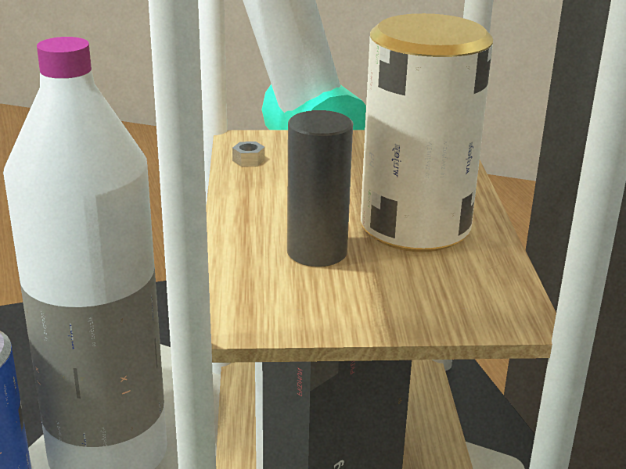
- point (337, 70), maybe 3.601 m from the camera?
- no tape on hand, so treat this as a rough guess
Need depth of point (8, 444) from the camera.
0.624 m.

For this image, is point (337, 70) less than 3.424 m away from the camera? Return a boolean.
True

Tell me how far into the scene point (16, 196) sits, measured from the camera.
0.567 m.

